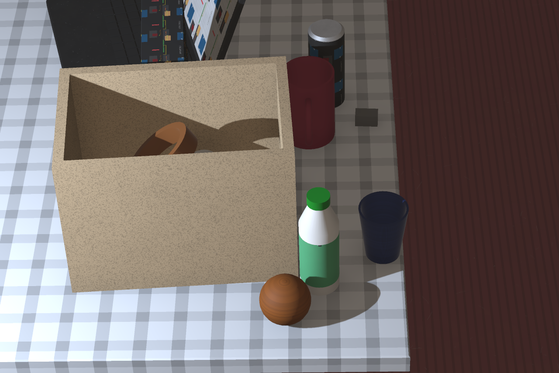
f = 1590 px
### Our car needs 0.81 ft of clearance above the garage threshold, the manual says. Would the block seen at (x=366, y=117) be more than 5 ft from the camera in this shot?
yes

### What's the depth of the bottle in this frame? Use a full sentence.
The camera sees the bottle at a depth of 7 ft.

